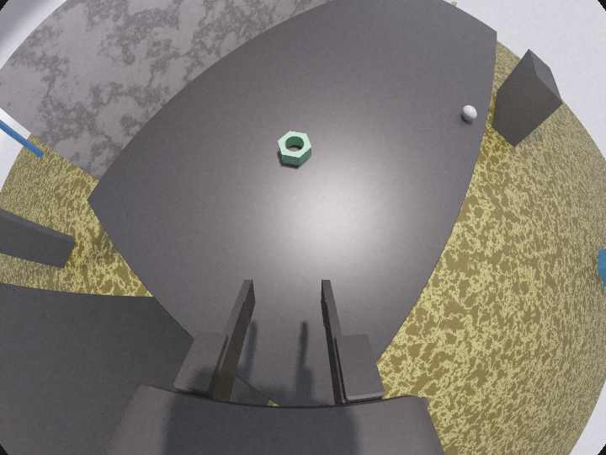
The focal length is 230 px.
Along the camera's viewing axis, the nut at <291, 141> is 29.6 cm out.
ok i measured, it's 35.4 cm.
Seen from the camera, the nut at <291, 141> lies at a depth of 35.4 cm.
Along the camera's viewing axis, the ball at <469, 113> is 36.1 cm out.
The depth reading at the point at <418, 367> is 108.7 cm.
